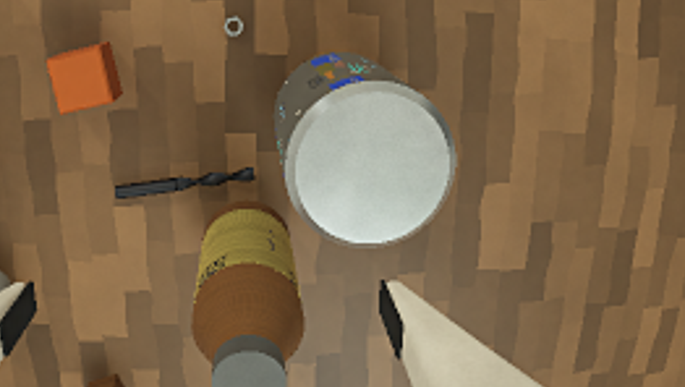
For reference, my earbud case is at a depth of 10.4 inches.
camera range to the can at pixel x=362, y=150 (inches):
11
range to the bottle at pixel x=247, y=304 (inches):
11.2
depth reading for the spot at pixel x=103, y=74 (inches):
12.9
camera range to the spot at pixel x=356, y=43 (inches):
14.7
